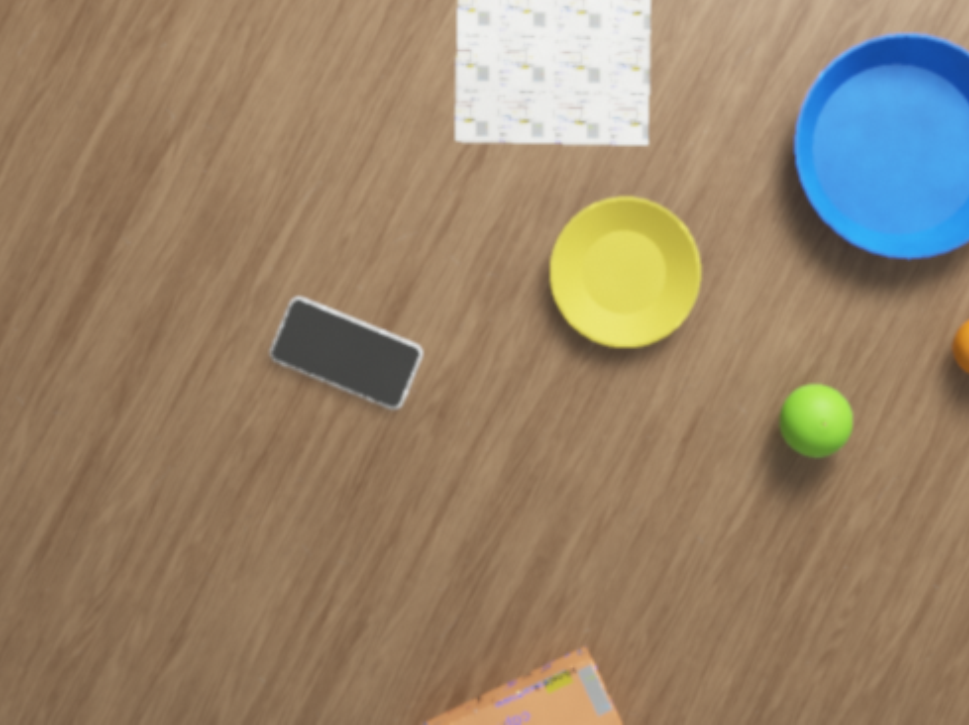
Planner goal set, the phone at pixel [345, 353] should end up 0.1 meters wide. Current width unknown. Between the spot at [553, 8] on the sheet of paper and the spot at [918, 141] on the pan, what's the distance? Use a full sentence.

From the spot at [553, 8] on the sheet of paper to the spot at [918, 141] on the pan it is 0.42 meters.

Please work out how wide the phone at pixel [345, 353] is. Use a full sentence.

The true width of the phone at pixel [345, 353] is 0.07 meters.

